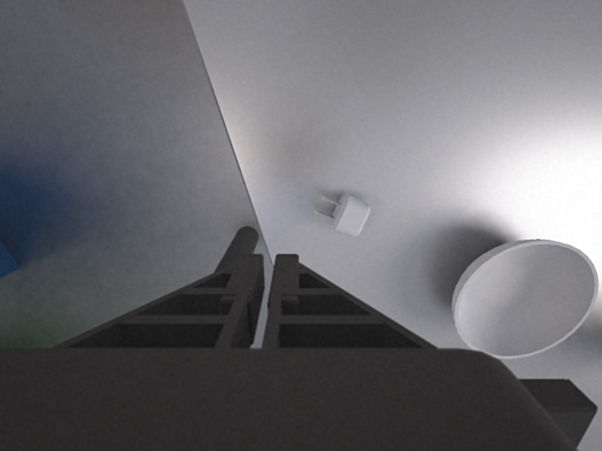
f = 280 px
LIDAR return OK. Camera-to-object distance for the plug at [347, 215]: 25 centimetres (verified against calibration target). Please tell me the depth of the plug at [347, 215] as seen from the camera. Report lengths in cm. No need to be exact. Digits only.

25

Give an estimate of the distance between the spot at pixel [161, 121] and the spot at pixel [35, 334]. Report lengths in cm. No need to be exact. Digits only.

137

